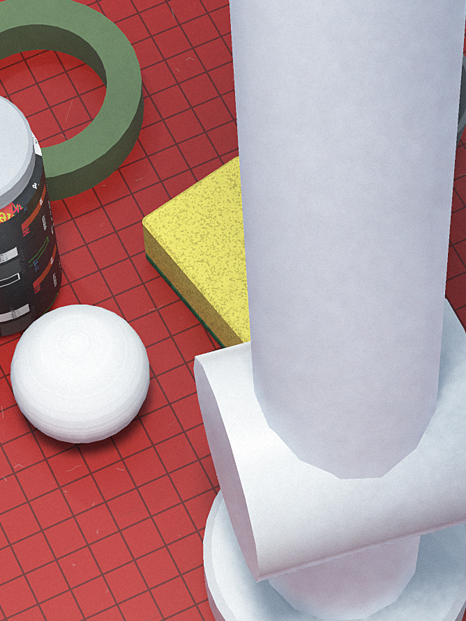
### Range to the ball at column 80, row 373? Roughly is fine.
109 centimeters

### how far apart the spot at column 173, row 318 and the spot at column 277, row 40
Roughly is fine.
49 centimeters

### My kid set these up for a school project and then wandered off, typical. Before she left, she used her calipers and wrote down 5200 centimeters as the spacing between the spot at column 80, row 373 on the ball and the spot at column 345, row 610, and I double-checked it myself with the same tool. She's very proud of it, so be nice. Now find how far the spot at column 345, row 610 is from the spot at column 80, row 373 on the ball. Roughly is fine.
Roughly 17 centimeters. The 5200 centimeters figure must have the wrong number or unit.

